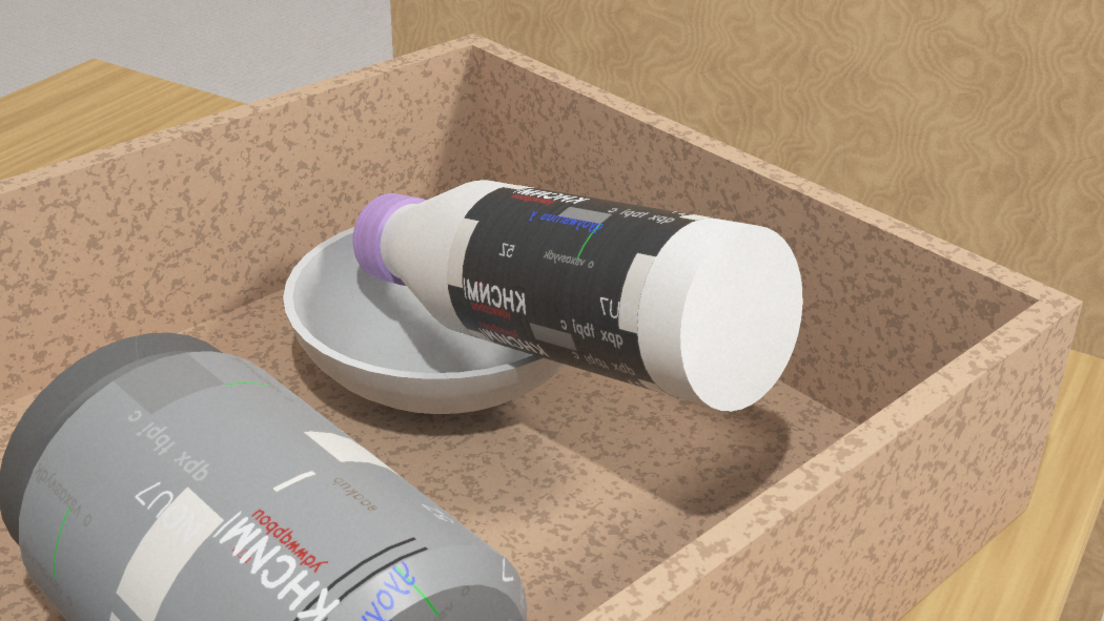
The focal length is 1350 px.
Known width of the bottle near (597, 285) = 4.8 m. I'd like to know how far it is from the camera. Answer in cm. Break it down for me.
4.8 m can't be right, so I'll go by the picture.
Physical size ≈ 4.8 cm
Endpoints: (553, 361), (599, 198)
Apparent size = √((599 - 553)² + (361 - 198)²) = 169 px
Depth = focal length · physical size / apparent size = 1350 · 4.8 / 169 = 38.3 cm
